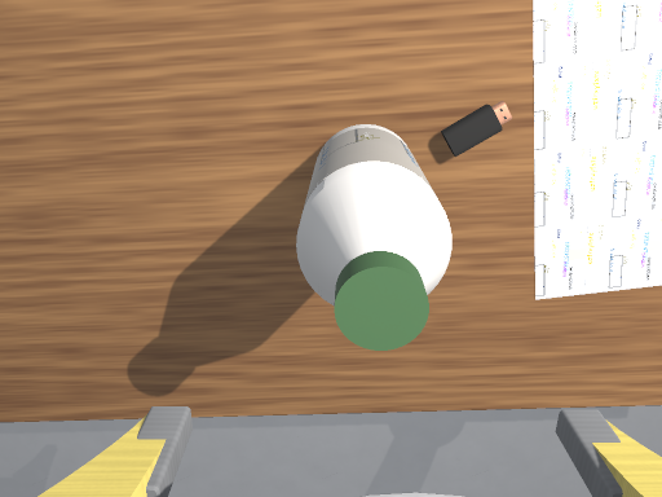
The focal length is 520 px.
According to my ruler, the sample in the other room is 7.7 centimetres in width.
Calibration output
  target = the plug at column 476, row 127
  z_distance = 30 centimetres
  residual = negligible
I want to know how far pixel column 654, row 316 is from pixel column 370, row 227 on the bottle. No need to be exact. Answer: It comes to 27 centimetres.
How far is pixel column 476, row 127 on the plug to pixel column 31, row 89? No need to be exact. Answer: Straight line: 26 centimetres.
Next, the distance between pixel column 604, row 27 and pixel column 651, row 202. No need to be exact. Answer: Straight line: 11 centimetres.
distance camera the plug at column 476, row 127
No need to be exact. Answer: The depth is 30 centimetres.
